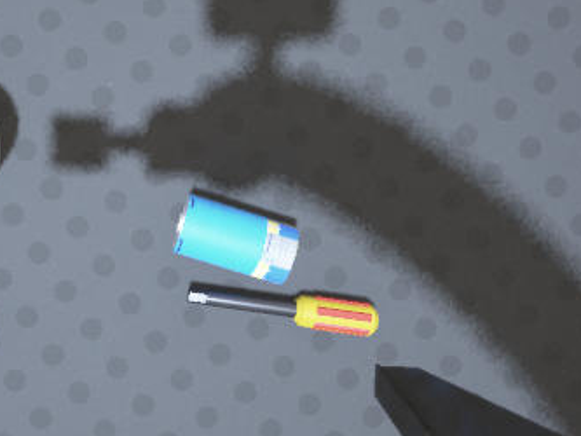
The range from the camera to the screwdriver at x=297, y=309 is 0.37 metres.
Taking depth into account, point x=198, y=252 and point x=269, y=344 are 0.08 metres apart.
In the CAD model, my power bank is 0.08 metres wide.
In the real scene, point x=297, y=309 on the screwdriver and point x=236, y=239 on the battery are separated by 0.06 metres, point to point.
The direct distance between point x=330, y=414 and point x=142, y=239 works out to 0.15 metres.
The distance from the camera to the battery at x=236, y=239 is 0.34 metres.
